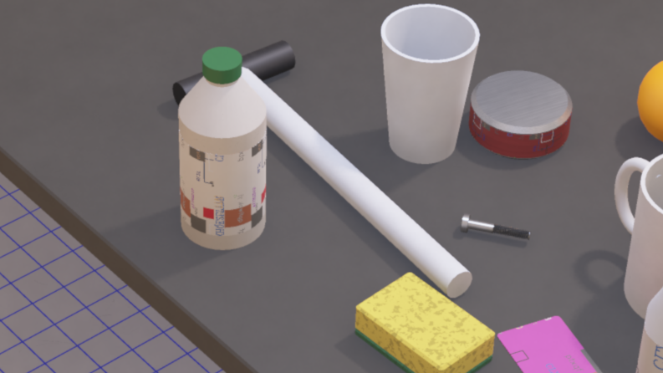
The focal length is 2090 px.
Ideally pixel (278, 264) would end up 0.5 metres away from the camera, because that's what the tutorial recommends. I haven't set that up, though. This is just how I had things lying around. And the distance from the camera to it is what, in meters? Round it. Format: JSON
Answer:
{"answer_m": 1.6}
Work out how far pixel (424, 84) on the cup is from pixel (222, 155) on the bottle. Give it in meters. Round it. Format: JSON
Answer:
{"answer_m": 0.2}
